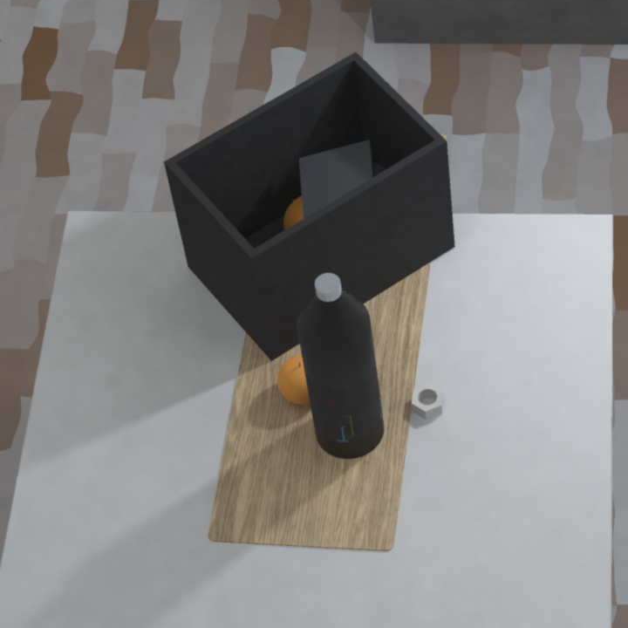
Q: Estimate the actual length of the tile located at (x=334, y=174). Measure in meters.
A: 0.1 m
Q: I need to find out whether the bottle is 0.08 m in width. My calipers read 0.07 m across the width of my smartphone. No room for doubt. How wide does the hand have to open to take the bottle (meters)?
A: 0.09 m
